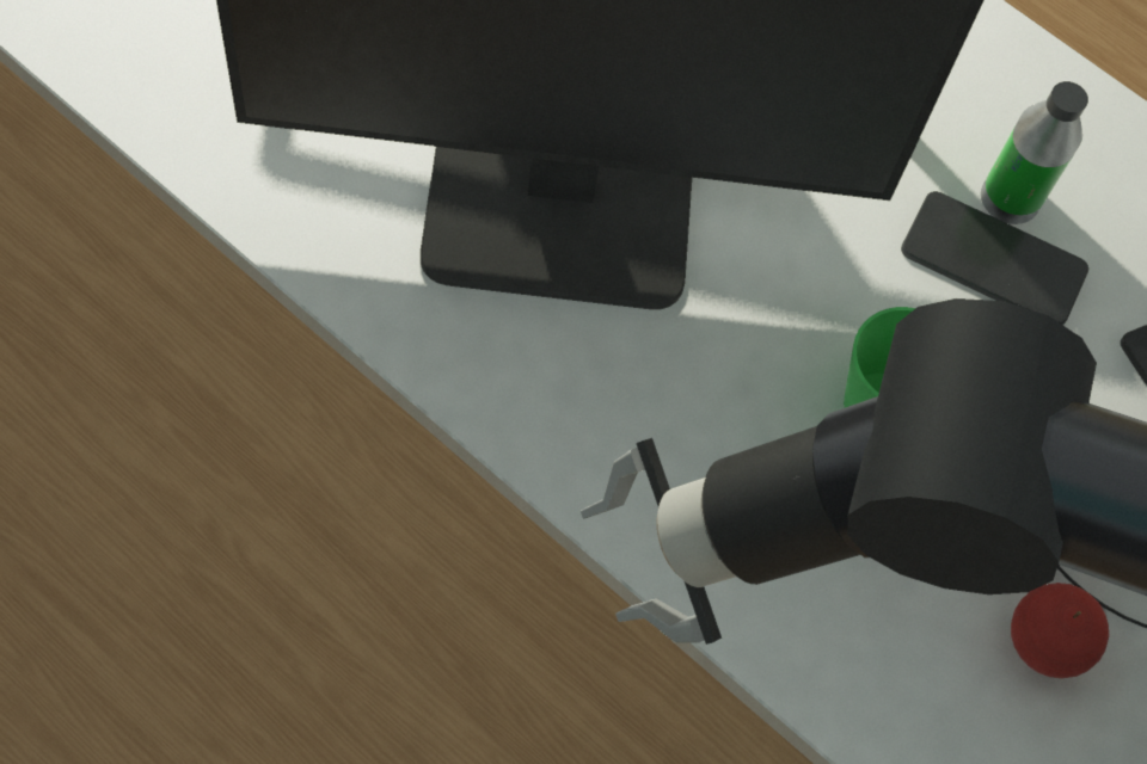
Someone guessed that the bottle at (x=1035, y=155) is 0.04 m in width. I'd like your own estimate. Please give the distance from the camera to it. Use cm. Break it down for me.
Actual size ~ 5.1 cm
Edges: (1010, 136), (1065, 167)
Size in pixels = sqrt((1065 - 1010)**2 + (167 - 136)**2) = 63 px
Focal length ~ 1700 px
Distance = focal length * actual size / size in pixels = 1700 * 5.1 / 63 = 137.6 cm
